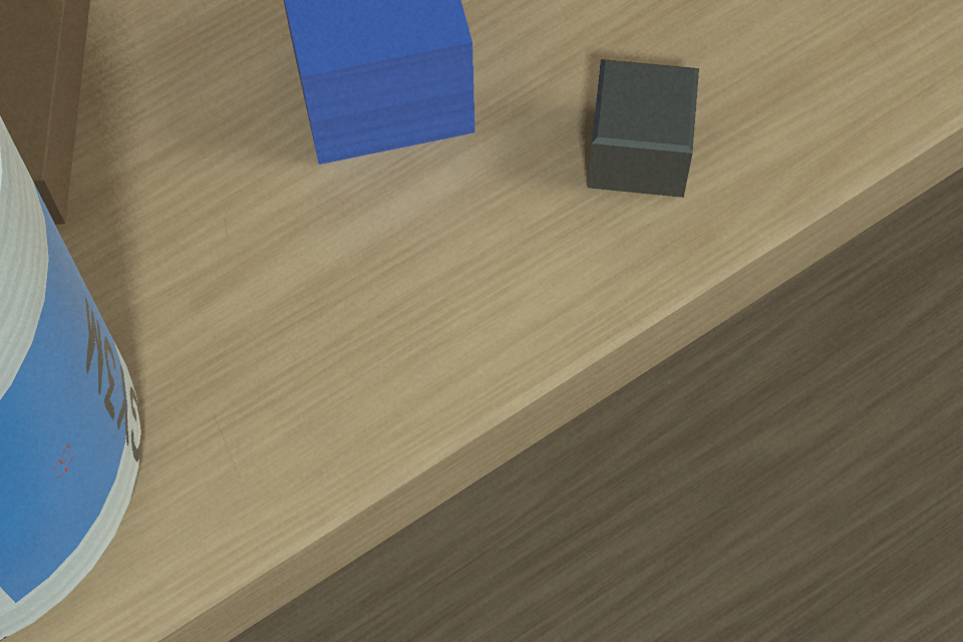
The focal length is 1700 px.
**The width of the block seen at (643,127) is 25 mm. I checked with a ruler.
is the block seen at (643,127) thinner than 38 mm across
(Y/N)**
Y

